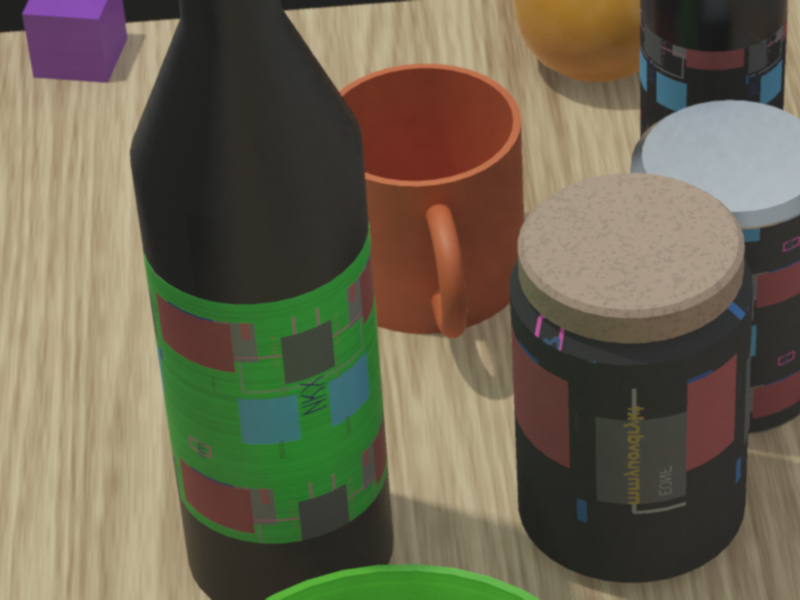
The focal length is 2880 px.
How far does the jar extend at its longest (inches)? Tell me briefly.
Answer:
5.8 inches.
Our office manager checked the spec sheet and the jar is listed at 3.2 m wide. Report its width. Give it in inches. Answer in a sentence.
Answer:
Roughly 3.2 inches. The 3.2 m figure must have the wrong number or unit.
